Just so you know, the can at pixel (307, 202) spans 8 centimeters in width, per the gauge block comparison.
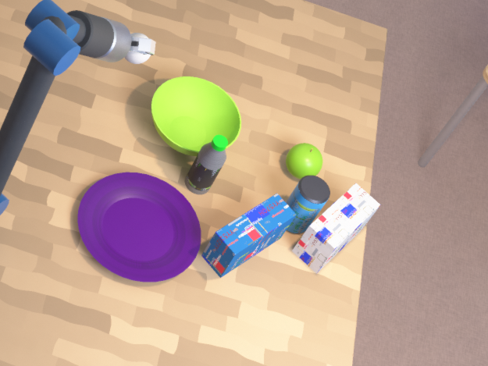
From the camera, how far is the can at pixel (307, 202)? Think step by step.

Real size = 8.0 cm (from the question)
Edge pixels: (290, 195), (318, 213)
Apparent size = sqrt((318 - 290)**2 + (213 - 195)**2) = 33 px
Focal length ~ 1340 px
Depth = focal length * real size / apparent size = 1340 * 8.0 / 33 = 324.8 cm
